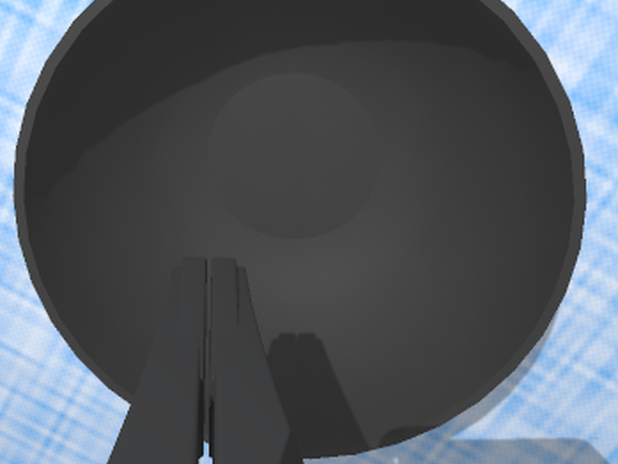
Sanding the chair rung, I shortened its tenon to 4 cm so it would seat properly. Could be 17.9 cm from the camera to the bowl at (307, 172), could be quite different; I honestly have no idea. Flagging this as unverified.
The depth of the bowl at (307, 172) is 24.9 cm.
